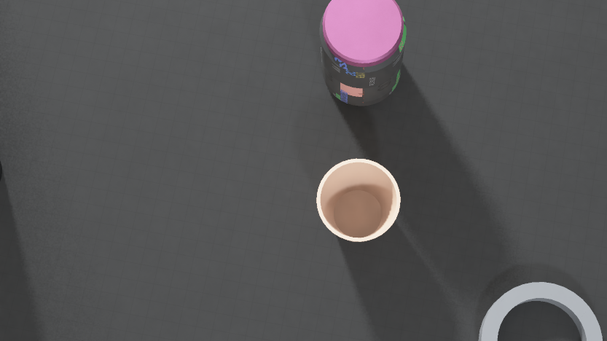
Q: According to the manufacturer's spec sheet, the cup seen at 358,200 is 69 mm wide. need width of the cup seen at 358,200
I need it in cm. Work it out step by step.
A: Physical span ≈ 6.9 cm (as stated)
No estimate is needed, so the answer is 6.9 cm.
